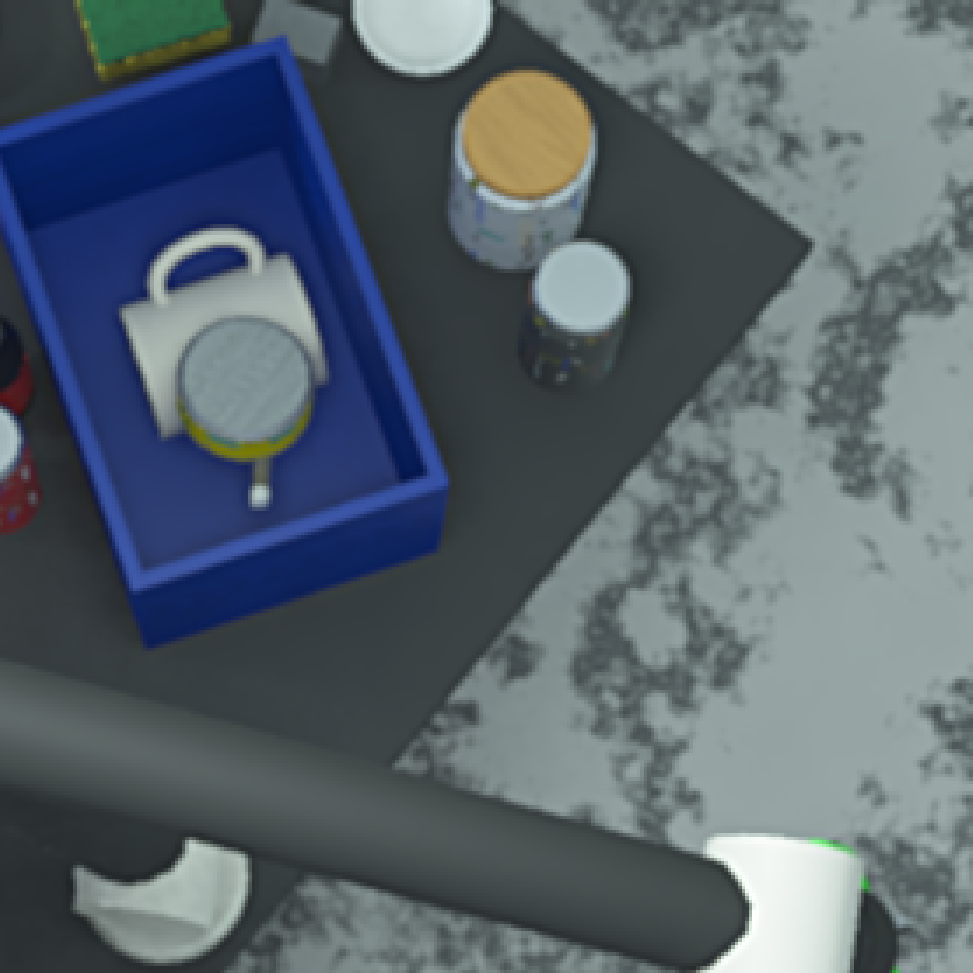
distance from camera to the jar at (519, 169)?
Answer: Somewhere near 7.1 feet.
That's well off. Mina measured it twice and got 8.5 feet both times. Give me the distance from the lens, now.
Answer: That's 8.5 feet.
